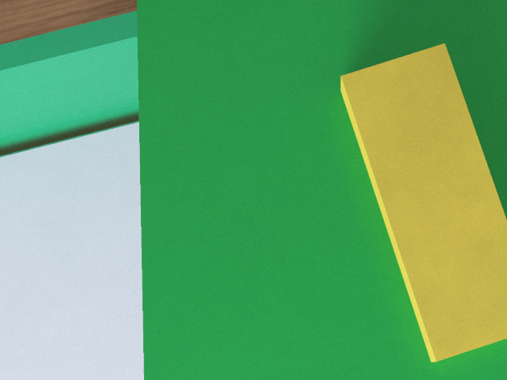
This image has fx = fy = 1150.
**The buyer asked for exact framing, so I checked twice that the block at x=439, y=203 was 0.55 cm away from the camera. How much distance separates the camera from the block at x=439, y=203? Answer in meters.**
I think there's been a mix-up: it looks like 0.55 m, not 0.55 cm.

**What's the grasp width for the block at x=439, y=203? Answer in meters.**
Around 0.06 m

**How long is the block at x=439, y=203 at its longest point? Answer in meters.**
Around 0.14 m

